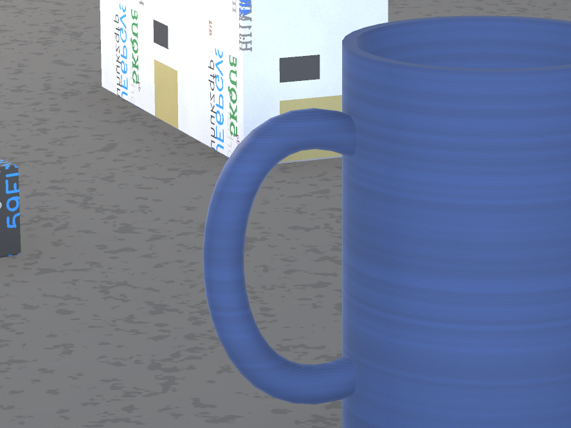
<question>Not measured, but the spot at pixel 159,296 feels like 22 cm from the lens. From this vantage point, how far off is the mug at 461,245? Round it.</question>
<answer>around 63 cm</answer>
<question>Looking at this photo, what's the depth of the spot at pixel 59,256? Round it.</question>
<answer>around 87 cm</answer>
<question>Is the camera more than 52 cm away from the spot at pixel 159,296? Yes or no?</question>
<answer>yes</answer>
